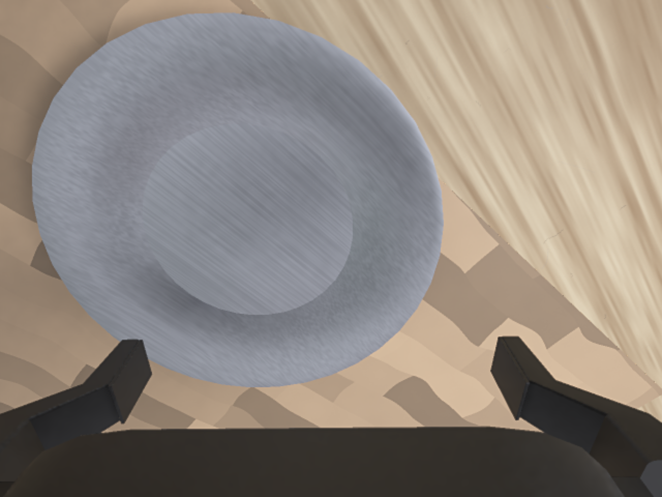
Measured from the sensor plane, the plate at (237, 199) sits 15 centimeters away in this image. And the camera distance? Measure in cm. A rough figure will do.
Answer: 15 centimeters
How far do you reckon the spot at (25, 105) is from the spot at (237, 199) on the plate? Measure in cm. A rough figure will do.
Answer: 8 centimeters
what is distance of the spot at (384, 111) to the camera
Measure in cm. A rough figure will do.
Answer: 12 centimeters
